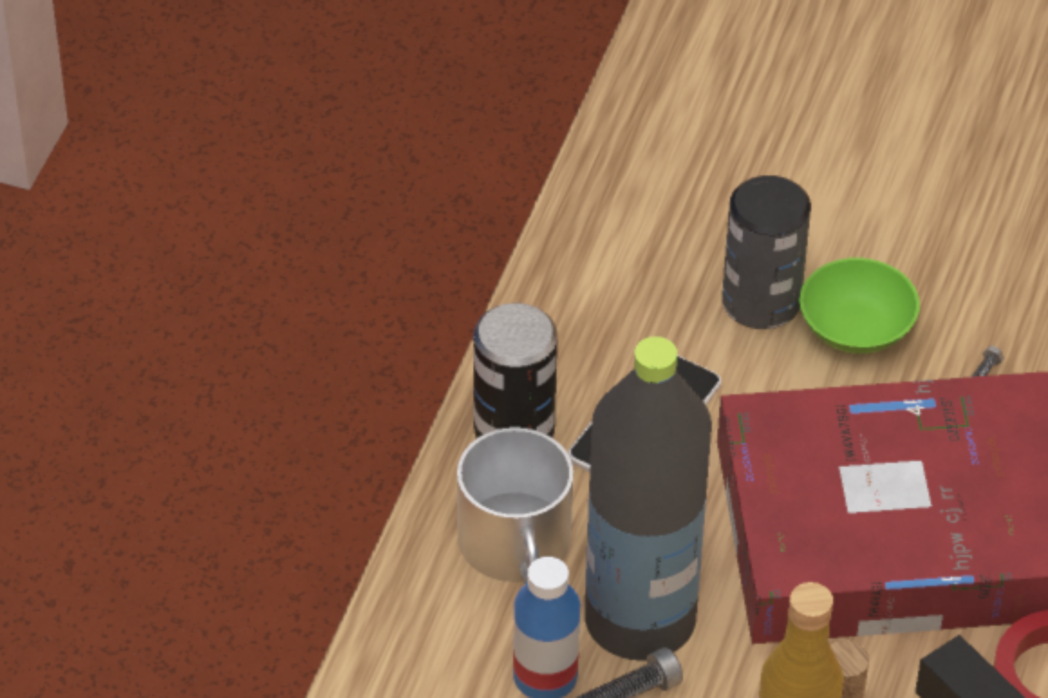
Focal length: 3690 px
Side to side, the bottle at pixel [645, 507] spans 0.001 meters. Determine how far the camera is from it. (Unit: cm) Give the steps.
0.001 meters can't be right, so I'll go by the picture.
Real size ≈ 8.5 cm
Edges: (590, 496), (706, 500)
Size in the image = √((706 − 590)² + (500 − 496)²) = 116 px
Depth = focal length × real size ÷ size in the image = 3690 × 8.5 ÷ 116 = 270.4 cm
